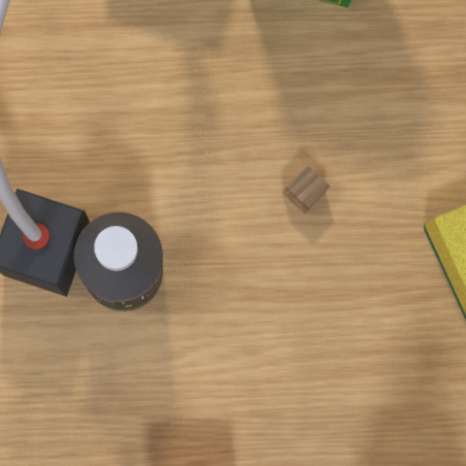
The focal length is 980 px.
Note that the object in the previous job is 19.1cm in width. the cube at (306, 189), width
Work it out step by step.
Distance from the camera ~ 80.9 cm
Edge pixels: (293, 202), (318, 176)
Size in the image = sqrt((318 - 293)**2 + (202 - 176)**2) = 36 px
Real size = distance from the camera * size in the image / focal length = 80.9 * 36 / 980 = 3.0 cm
